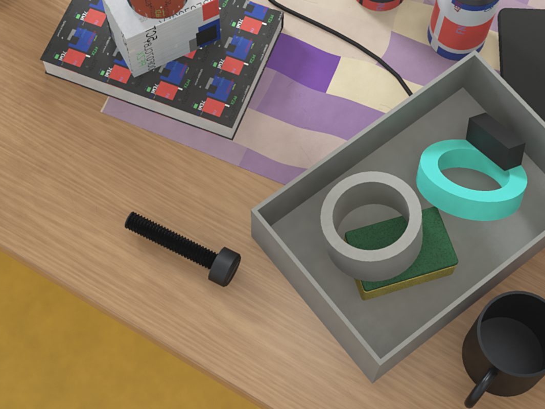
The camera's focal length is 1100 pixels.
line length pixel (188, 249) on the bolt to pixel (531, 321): 36 centimetres
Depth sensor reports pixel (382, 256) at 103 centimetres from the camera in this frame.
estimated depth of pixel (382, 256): 103 centimetres
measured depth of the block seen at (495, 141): 111 centimetres
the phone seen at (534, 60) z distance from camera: 120 centimetres
